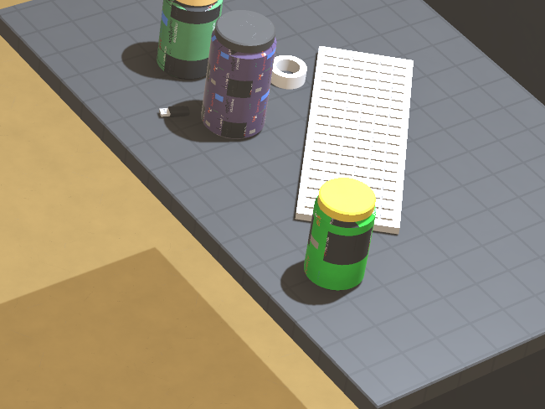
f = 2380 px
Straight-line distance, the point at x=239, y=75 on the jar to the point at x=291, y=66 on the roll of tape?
~0.21 m

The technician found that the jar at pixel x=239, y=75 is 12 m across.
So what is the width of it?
It looks closer to 0.08 m, so I'd double-check that 12 m.

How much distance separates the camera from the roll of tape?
~3.2 m

